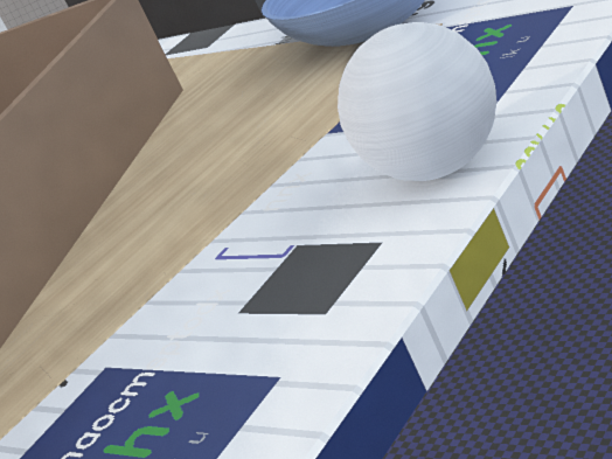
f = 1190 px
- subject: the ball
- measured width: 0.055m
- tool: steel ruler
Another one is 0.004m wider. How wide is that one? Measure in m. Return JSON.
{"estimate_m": 0.059}
